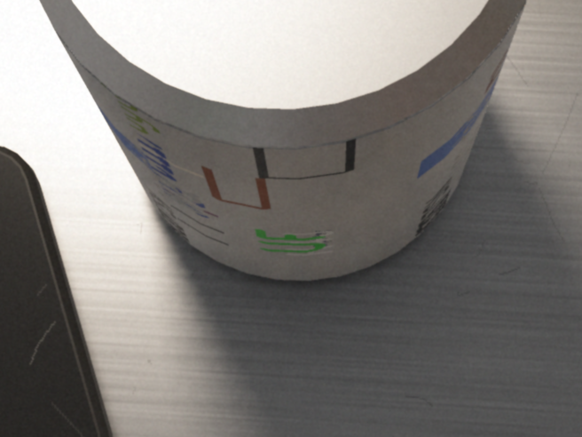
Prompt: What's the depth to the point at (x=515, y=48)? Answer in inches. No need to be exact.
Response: 12 inches

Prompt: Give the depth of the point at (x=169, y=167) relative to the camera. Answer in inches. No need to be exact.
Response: 8 inches

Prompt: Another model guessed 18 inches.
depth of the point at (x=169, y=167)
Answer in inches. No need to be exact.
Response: 8 inches

